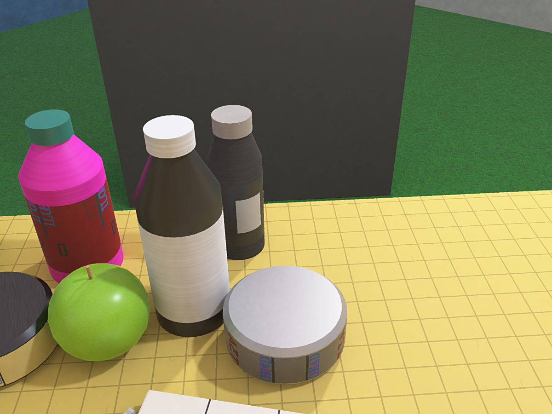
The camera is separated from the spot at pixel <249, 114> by 417 mm.
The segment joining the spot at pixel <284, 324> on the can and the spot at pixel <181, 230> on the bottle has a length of 92 mm.
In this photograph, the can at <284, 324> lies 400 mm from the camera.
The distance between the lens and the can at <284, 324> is 400 mm.
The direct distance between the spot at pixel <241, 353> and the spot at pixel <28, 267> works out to 232 mm.
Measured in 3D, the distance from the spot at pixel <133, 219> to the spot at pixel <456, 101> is 2395 mm.
